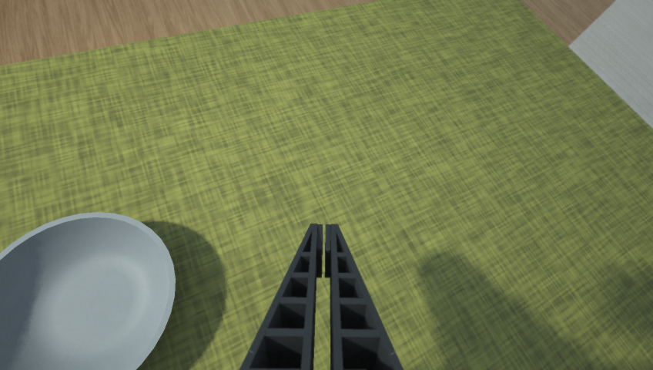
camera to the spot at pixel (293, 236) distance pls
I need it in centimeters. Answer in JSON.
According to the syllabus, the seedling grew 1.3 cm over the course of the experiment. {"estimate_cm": 19.8}
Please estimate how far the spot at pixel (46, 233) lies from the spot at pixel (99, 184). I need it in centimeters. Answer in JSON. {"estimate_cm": 4.4}
